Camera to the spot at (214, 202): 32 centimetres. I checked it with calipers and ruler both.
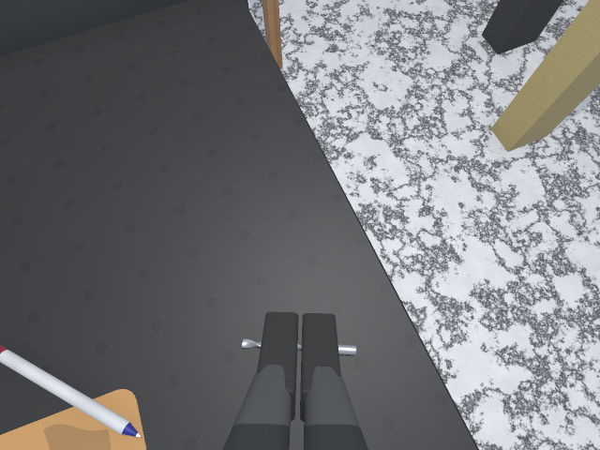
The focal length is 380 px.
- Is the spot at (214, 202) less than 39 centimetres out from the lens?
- yes
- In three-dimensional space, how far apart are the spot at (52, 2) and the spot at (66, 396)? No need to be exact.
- about 35 centimetres
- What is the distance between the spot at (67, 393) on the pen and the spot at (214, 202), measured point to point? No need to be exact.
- about 17 centimetres
